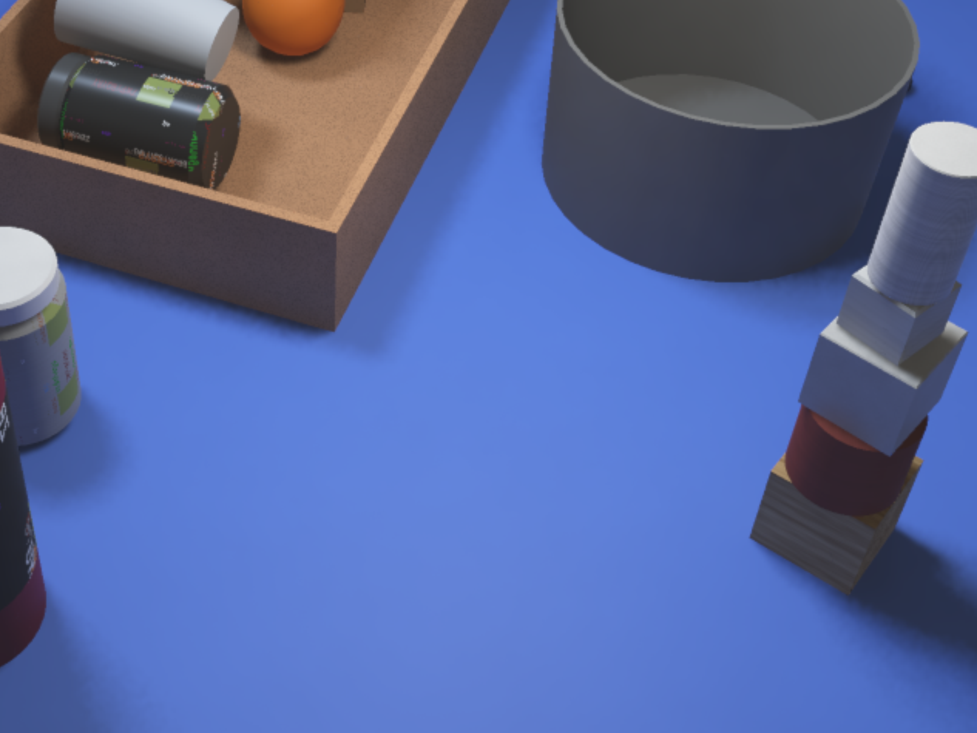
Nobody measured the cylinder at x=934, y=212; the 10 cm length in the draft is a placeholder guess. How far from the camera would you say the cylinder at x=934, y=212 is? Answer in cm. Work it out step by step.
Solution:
Physical span ≈ 7.5 cm
Endpoints: (904, 301), (965, 125)
Span in pixels = √((965 − 904)² + (301 − 125)²) = 186 px
Focal length ≈ 1570 px
Depth = focal length × physical span ÷ span in pixels = 1570 × 7.5 ÷ 186 = 63.3 cm
